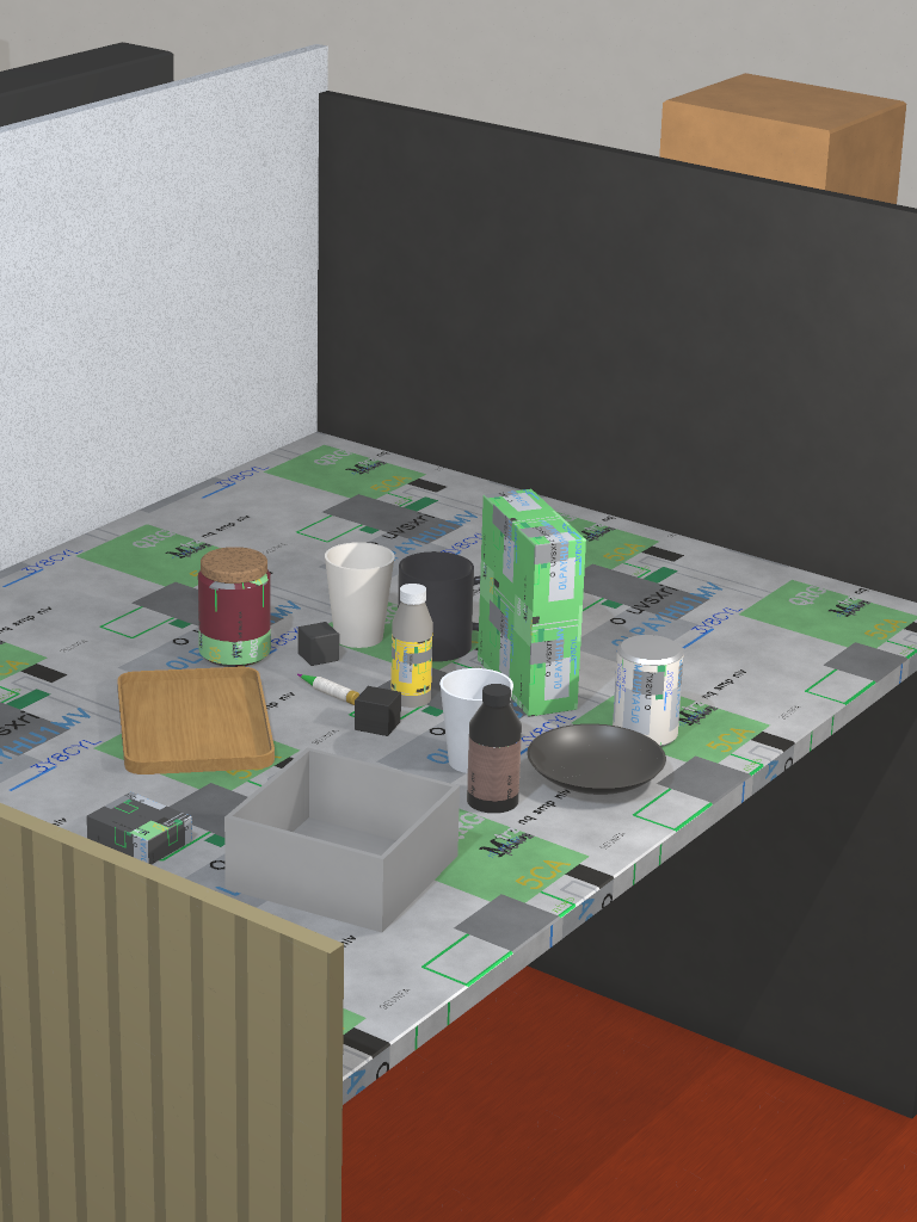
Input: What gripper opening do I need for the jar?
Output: 0.08 m
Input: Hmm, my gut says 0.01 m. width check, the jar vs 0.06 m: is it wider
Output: yes
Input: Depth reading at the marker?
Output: 3.05 m
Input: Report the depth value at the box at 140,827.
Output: 2.71 m
